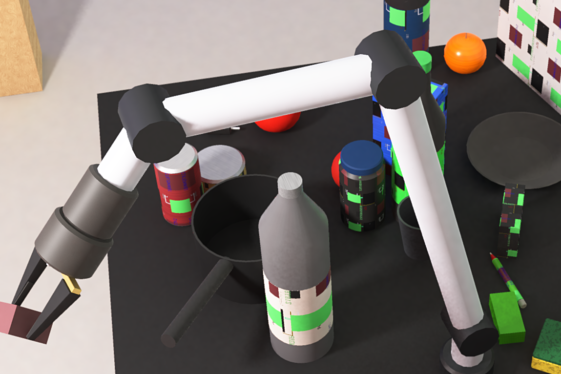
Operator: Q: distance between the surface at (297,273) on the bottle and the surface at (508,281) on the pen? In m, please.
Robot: about 0.36 m
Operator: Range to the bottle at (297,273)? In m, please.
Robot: about 1.56 m
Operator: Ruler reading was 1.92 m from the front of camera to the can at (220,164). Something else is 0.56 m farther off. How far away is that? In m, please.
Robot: 2.48 m
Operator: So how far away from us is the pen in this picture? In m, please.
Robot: about 1.76 m
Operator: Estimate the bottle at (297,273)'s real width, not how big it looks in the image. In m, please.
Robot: about 0.09 m
